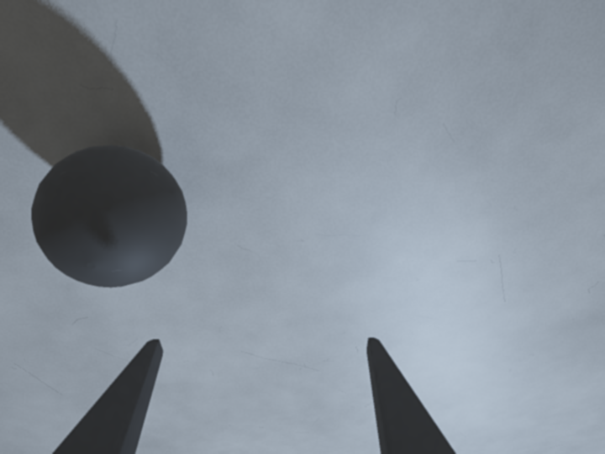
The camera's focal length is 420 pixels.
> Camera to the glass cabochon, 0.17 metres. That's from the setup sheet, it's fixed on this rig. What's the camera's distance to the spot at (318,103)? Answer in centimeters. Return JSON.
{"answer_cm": 13.1}
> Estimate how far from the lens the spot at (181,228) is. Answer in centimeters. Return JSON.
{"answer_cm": 12.6}
